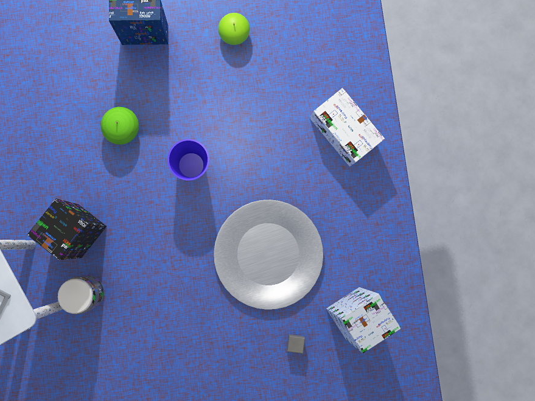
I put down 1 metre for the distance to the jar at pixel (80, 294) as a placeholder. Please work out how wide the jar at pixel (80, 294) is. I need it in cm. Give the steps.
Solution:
Distance from the camera ≈ 134.0 cm
Opposite edges: (75, 277), (86, 311)
Apparent size = √((86 - 75)² + (311 - 277)²) = 36 px
Focal length ≈ 760 px
Real size = distance from the camera · apparent size / focal length = 134.0 · 36 / 760 = 6.3 cm
